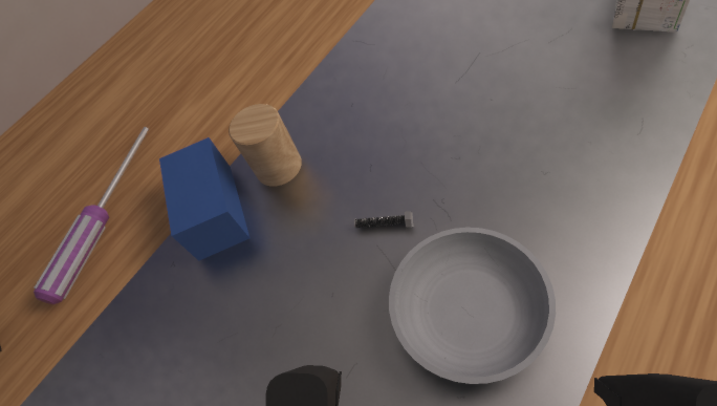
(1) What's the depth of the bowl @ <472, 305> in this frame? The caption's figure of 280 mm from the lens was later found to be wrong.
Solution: 262 mm
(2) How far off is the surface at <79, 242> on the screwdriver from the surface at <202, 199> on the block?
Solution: 99 mm
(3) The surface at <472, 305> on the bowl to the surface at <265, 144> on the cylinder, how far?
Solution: 153 mm
